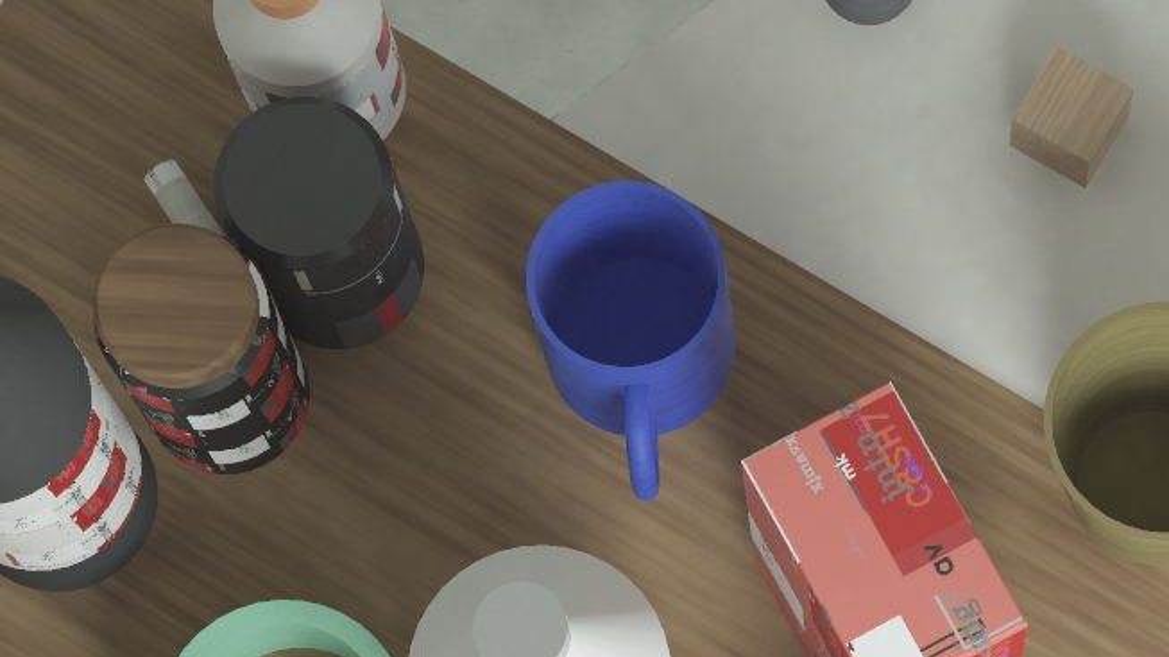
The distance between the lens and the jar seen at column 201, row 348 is 165 cm.
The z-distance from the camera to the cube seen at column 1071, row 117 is 178 cm.
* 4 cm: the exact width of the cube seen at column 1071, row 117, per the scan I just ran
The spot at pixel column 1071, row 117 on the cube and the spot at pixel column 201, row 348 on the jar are 37 cm apart.
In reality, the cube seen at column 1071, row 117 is 4 cm wide.
